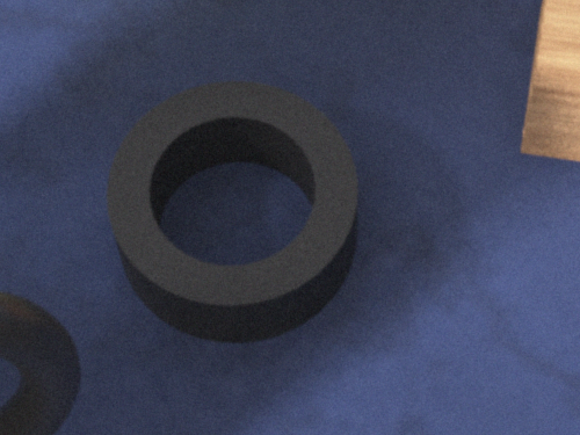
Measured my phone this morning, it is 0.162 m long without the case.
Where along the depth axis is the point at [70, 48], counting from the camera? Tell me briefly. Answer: Depth: 0.375 m.
